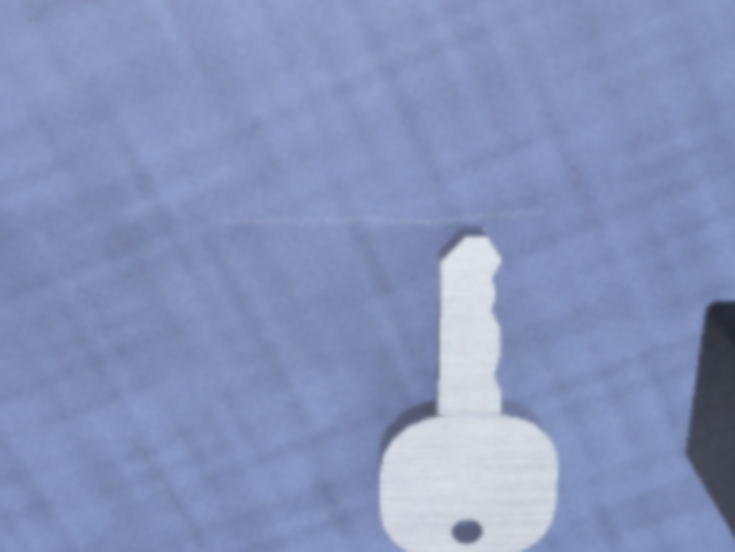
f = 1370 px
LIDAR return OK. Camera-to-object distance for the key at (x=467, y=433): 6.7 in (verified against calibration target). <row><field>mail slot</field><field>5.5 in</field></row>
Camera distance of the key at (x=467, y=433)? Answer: 6.7 in
